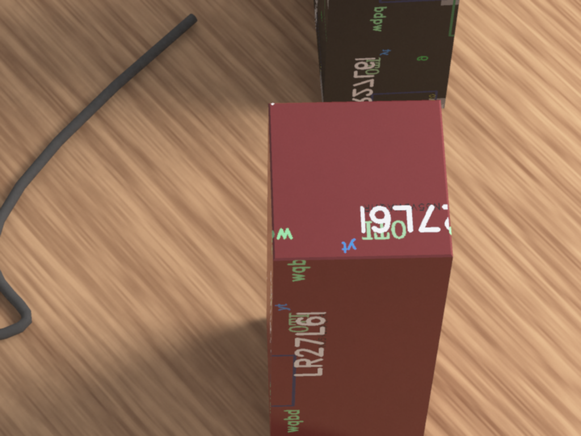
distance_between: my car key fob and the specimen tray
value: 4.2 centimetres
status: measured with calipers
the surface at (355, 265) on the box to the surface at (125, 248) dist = 23.8 centimetres.
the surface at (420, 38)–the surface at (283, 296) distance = 22.5 centimetres.
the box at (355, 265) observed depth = 83 centimetres.
